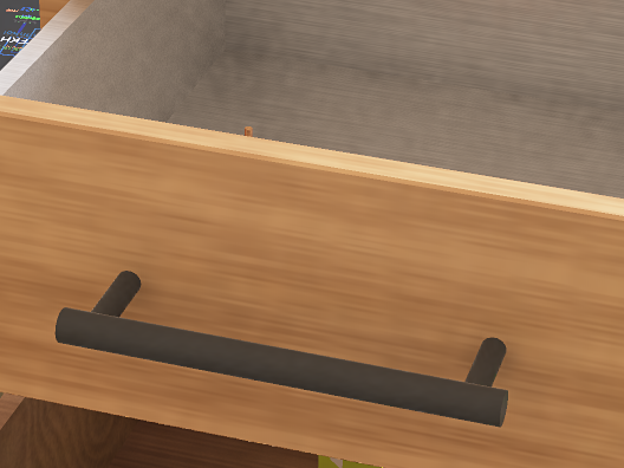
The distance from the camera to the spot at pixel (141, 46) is 33 inches.
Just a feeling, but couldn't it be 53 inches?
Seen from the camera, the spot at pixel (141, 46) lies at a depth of 33 inches.
